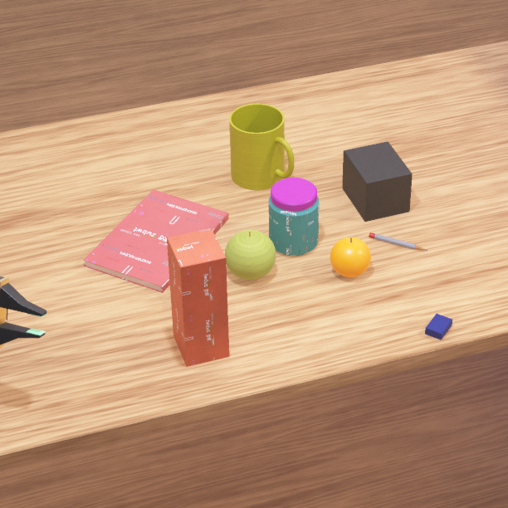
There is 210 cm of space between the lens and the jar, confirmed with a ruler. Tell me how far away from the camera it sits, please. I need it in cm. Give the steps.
Distance = 210.0 cm (given)
There's nothing to calculate: the depth is 210.0 cm.
